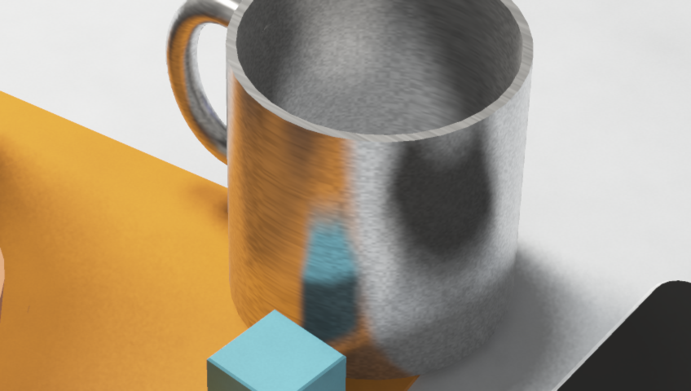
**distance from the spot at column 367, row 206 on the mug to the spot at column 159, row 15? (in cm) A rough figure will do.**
about 21 cm

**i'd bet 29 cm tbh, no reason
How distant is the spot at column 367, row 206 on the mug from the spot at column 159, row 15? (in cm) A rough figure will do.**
about 21 cm

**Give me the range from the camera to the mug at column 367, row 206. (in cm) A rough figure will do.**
about 73 cm

